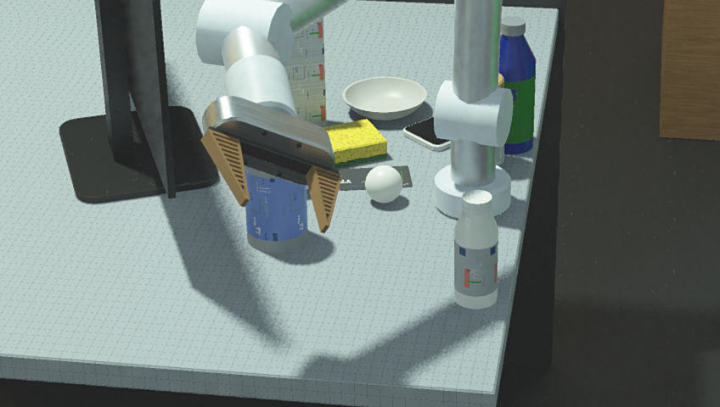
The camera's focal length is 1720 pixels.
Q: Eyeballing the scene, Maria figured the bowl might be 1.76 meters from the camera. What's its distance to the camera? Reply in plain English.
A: The bowl sits 2.21 meters from the camera.
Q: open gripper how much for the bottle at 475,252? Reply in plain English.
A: The span of the bottle at 475,252 from edge to edge is 0.04 meters.
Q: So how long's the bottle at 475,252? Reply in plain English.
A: The true length of the bottle at 475,252, not its pixel size, is 0.12 meters.
